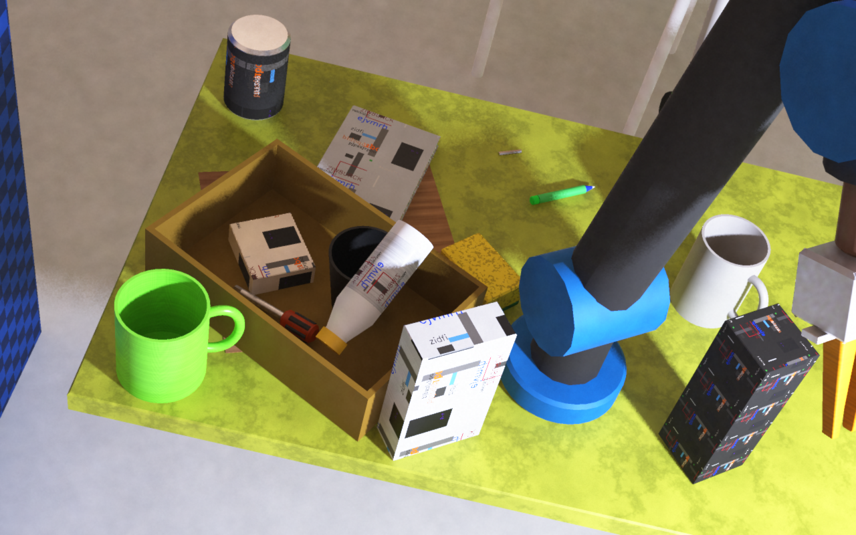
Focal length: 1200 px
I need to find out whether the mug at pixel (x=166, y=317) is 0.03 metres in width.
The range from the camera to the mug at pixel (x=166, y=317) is 1.22 metres.
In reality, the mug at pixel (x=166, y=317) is 0.12 metres wide.
